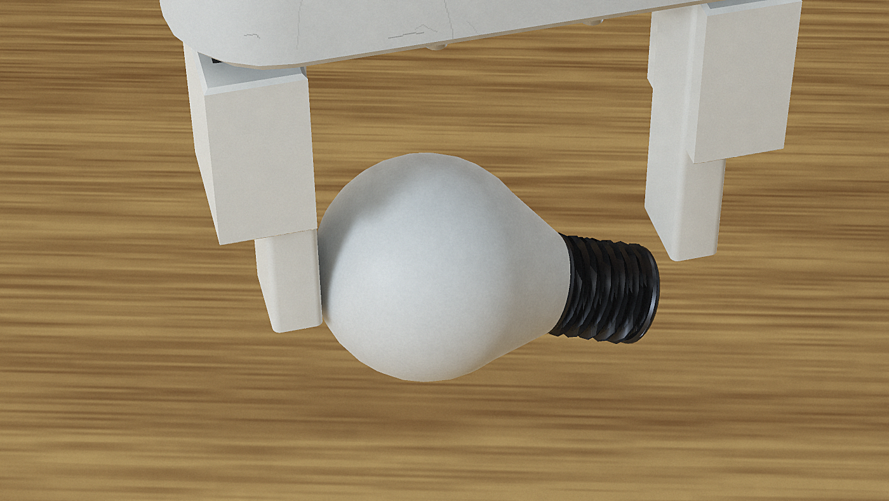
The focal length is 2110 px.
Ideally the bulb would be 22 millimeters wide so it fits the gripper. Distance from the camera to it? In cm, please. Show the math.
True size ≈ 4.5 cm
Edge pixels: (481, 167), (495, 358)
Size in pixels = sqrt((495 - 481)^2 + (358 - 167)^2) = 192 px
Distance = focal length * true size / size in pixels = 2110 * 4.5 / 192 = 49.5 cm
